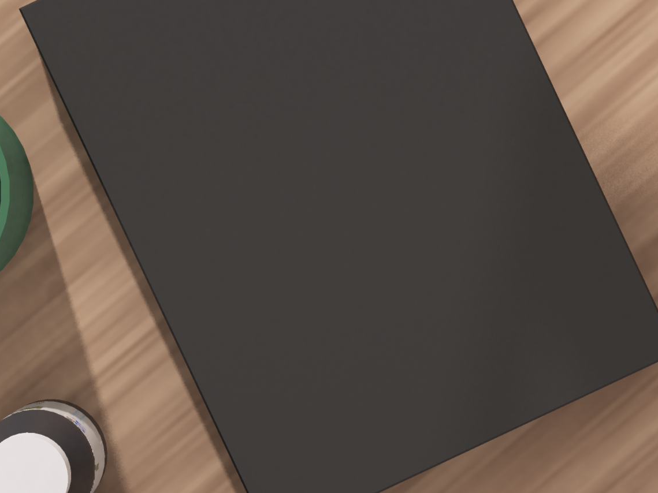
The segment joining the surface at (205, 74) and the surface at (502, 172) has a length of 11.5 cm.
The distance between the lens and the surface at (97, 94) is 109.1 cm.
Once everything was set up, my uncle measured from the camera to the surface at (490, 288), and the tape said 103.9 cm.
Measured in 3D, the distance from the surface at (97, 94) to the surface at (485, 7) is 13.9 cm.
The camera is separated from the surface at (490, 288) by 103.9 cm.
